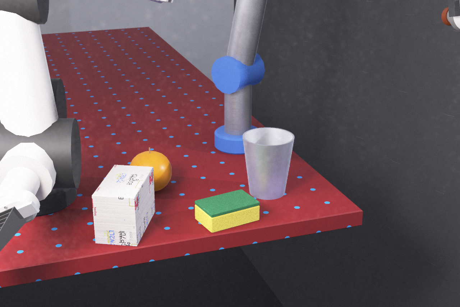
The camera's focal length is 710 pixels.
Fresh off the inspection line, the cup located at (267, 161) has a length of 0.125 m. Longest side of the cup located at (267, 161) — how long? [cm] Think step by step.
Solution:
Actual size = 12.5 cm (from the question)
Answer: 12.5 cm
